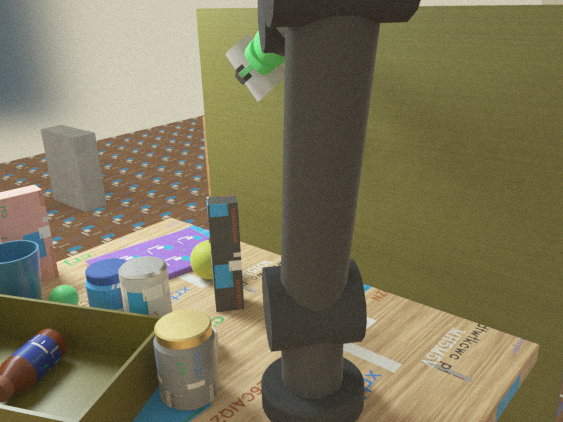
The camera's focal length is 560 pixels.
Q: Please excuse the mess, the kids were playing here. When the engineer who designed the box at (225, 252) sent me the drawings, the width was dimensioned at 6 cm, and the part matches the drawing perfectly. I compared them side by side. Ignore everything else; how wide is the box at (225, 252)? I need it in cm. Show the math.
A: Actual size: about 6.0 cm (your figure)
No estimate is needed, so the answer is 6.0 cm.
